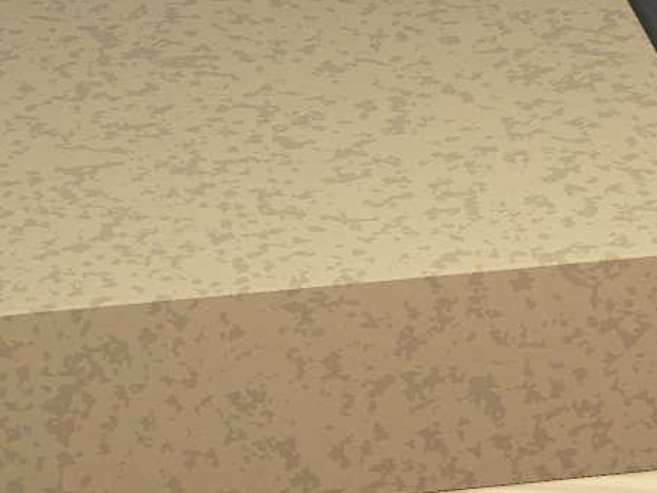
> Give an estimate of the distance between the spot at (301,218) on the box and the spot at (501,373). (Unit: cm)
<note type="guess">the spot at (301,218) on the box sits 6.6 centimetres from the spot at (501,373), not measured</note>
6.3 cm
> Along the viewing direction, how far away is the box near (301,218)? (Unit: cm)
104.2 cm
